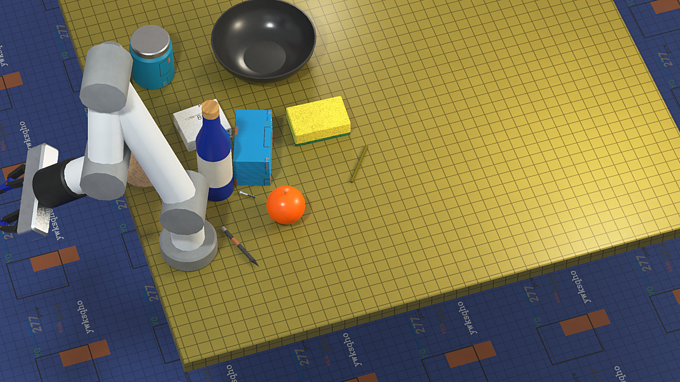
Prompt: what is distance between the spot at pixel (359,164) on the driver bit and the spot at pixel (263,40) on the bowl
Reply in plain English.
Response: The 3D distance between the spot at pixel (359,164) on the driver bit and the spot at pixel (263,40) on the bowl comes to 0.34 m.

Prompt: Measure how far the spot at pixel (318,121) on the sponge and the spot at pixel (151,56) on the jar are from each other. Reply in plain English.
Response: A string stretched from the spot at pixel (318,121) on the sponge to the spot at pixel (151,56) on the jar would measure 0.32 m.

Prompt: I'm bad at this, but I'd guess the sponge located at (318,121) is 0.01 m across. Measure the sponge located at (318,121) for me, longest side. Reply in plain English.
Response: The overall length of the sponge located at (318,121) works out to 0.11 m.

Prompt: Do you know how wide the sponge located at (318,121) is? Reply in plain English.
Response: Edge to edge, the sponge located at (318,121) spans 0.07 m.

